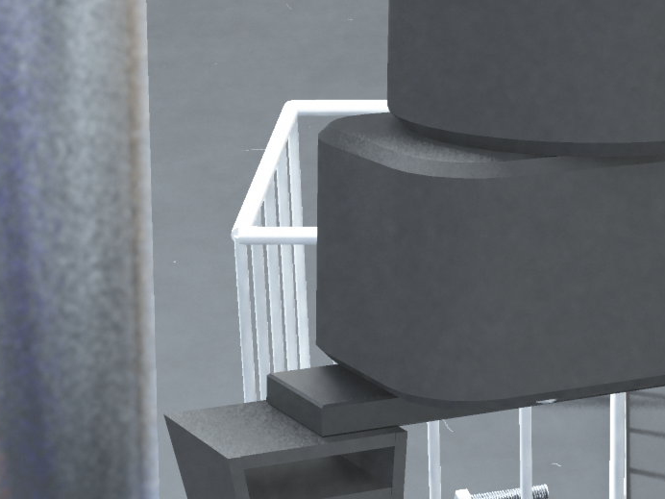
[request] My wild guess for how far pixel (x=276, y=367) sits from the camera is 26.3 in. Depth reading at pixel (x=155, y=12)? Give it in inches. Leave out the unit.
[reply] 82.1
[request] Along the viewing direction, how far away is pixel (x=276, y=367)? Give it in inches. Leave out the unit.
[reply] 48.4
